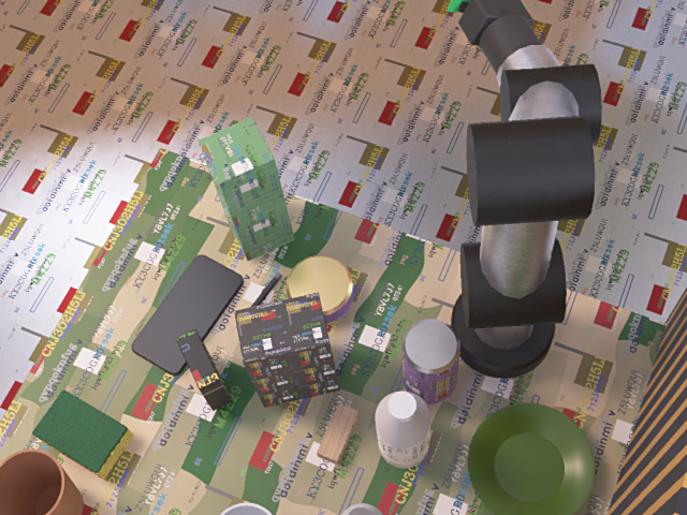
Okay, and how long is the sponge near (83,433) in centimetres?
10.4
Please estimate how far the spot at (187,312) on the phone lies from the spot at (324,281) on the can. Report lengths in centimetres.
18.4
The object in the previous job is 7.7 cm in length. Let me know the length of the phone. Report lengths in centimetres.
15.8
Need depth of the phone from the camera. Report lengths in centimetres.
126.6
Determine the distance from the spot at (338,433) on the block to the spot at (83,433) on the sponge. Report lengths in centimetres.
30.7
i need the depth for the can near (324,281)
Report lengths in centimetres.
124.3
